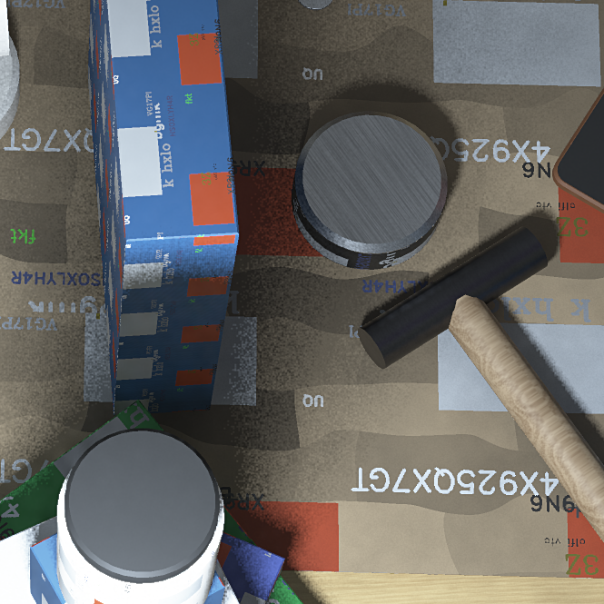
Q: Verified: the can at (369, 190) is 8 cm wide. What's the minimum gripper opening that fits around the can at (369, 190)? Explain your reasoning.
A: Physical size: about 8.0 cm (as stated)
No estimate is needed, so the answer is 8.0 cm.
